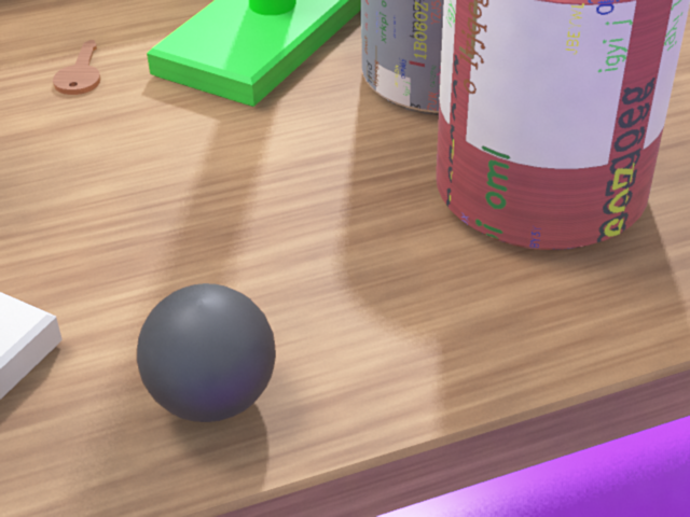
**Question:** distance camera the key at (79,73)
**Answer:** 498 mm

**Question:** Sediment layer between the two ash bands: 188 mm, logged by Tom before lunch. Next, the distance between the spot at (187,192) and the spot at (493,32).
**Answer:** 146 mm

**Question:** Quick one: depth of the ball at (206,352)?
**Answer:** 318 mm

